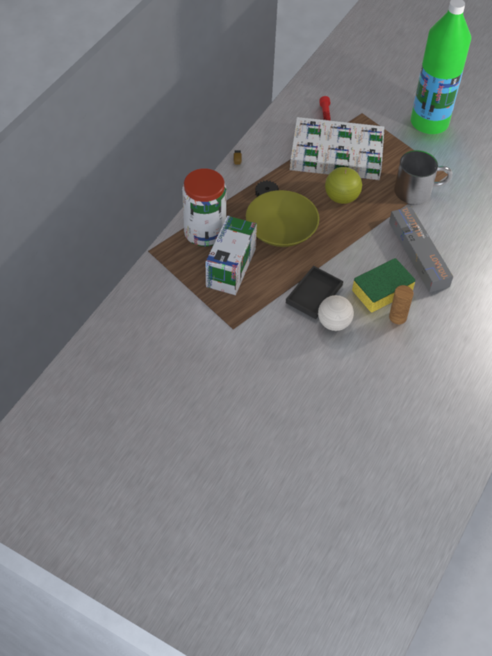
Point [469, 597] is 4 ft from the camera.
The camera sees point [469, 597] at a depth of 4 ft.
